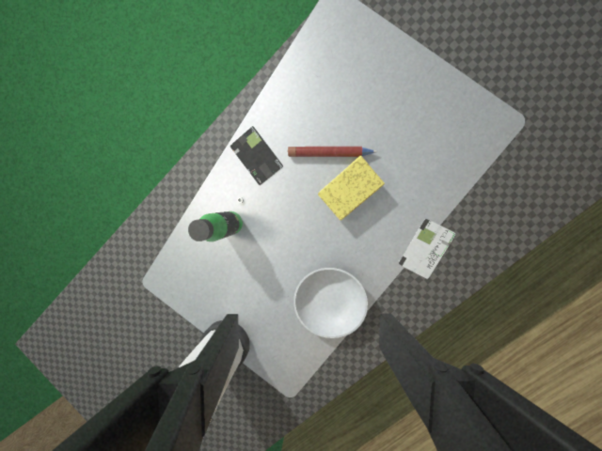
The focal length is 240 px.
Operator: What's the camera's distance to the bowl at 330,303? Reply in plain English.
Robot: Seen from the camera, the bowl at 330,303 lies at a depth of 41.6 cm.
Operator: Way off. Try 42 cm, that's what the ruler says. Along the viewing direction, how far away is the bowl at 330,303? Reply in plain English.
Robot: The camera sees the bowl at 330,303 at a depth of 42 cm.
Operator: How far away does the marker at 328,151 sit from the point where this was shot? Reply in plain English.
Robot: The camera is separated from the marker at 328,151 by 38.1 cm.
